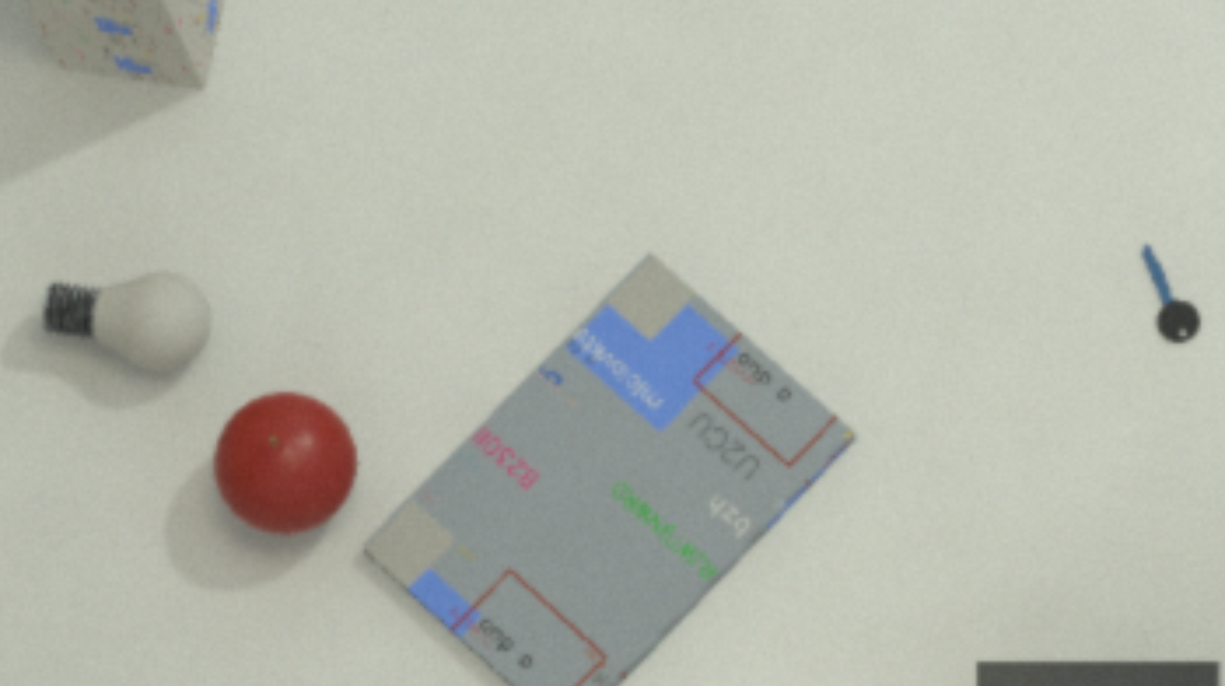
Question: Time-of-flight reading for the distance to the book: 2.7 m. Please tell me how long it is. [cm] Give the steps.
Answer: Depth = 270.0 cm (given)
Edges: (464, 642), (750, 344)
Size in pixels = √((750 - 464)² + (642 - 344)²) = 413 px
Focal length ≈ 5610 px
Physical size = depth · size in pixels / focal length = 270.0 · 413 / 5610 = 19.9 cm
